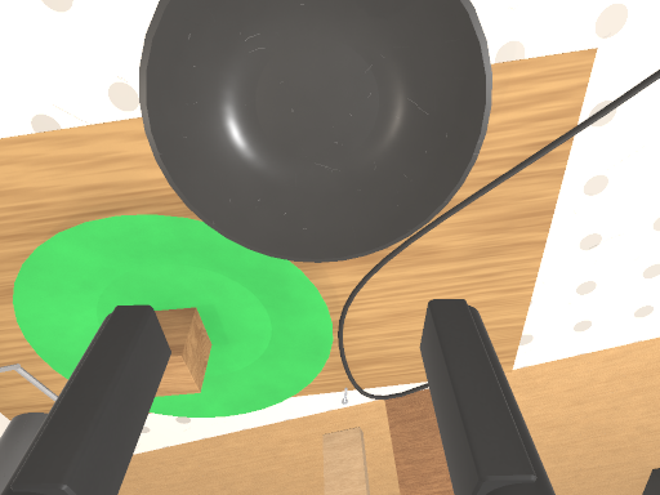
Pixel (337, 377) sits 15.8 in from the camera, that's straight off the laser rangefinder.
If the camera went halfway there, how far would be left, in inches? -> 7.9 in
